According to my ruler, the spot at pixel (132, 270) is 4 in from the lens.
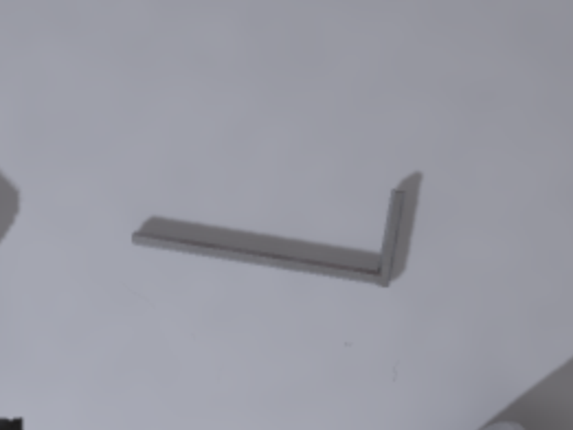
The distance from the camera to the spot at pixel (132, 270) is 4 in.
